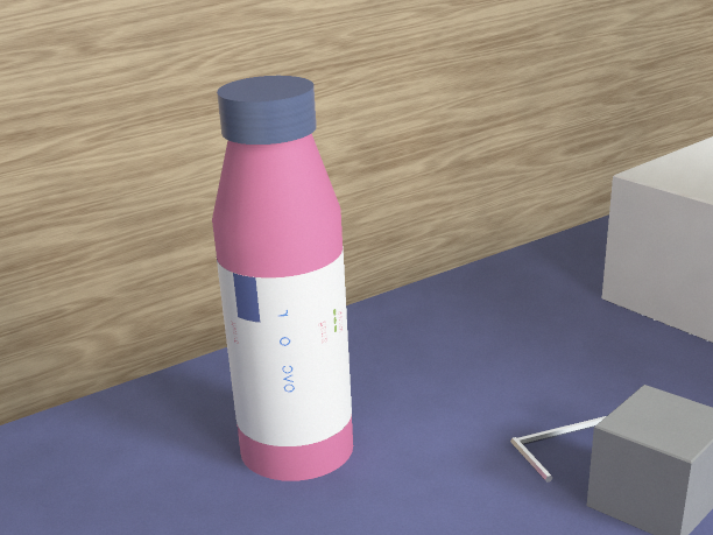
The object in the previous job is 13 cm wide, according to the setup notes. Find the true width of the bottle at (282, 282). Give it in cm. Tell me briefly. 4.1 cm
